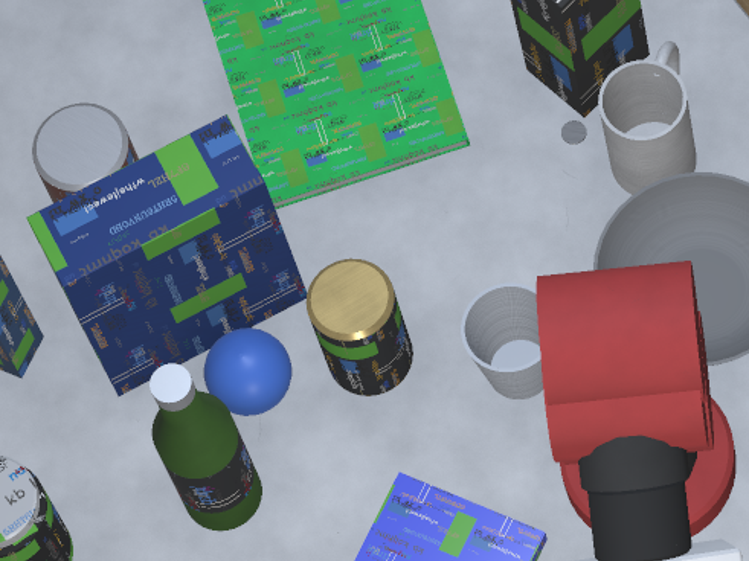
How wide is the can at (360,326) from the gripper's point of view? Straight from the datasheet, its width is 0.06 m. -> 0.06 m
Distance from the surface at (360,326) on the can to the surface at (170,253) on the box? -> I get 0.15 m.
